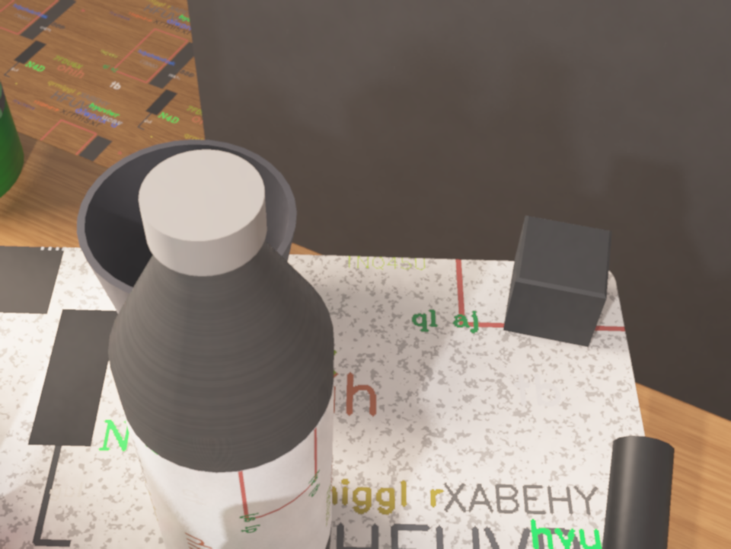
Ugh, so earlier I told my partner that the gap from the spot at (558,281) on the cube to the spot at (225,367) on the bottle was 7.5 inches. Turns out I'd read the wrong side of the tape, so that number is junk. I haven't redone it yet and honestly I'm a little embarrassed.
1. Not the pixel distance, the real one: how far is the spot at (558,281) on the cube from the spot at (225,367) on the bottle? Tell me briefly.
Just about 8.4 inches.
